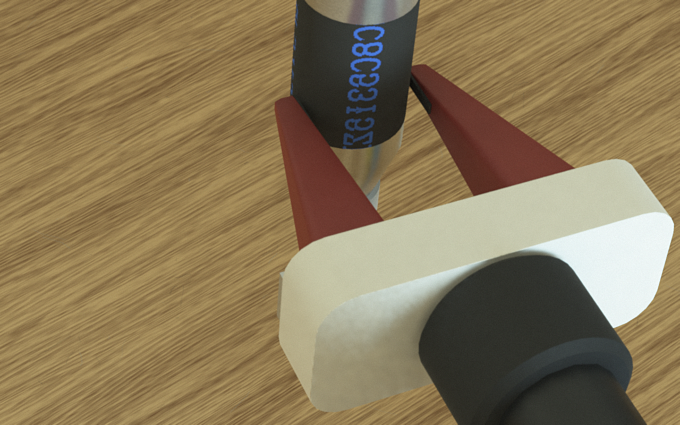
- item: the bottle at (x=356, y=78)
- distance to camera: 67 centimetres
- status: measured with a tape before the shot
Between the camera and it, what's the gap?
67 centimetres

